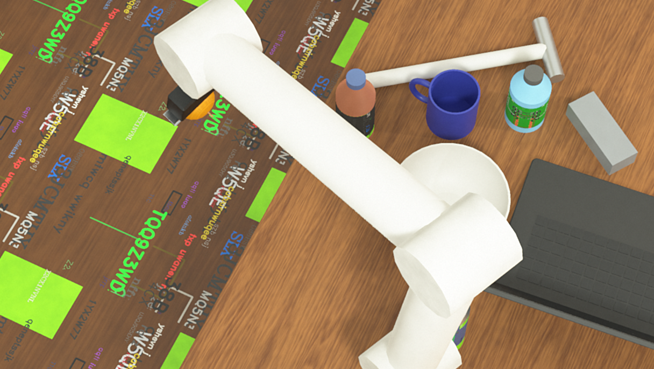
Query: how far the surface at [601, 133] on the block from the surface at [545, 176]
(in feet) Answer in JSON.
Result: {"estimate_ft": 0.4}
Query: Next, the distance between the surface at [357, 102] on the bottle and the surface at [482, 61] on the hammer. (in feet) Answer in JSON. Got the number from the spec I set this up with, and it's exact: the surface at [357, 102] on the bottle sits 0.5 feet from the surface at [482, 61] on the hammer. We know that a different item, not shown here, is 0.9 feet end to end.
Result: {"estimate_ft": 0.5}
